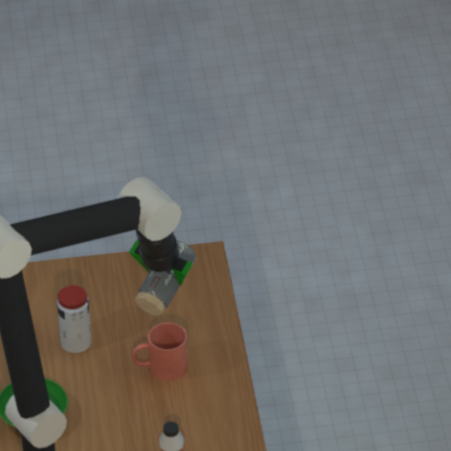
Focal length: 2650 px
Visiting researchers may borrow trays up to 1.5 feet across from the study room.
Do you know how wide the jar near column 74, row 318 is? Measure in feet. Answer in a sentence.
I'd estimate 0.2 feet.

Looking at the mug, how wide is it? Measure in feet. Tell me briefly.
0.4 feet

